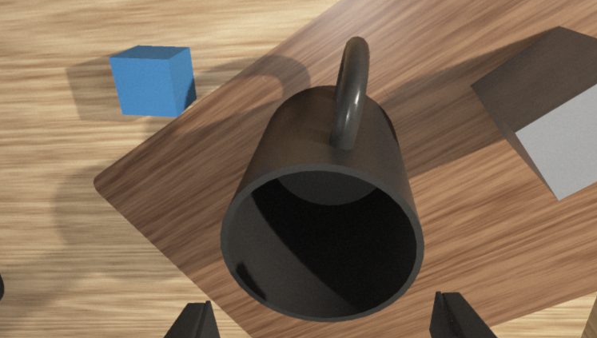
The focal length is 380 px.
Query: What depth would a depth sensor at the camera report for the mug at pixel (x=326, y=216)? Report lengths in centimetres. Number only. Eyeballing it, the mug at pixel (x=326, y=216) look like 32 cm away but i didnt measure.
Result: 24.6
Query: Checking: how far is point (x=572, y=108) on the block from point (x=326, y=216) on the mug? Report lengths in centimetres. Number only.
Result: 14.4
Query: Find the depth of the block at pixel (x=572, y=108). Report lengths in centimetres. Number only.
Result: 14.8
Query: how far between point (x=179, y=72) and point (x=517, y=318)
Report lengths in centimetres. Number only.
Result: 30.3
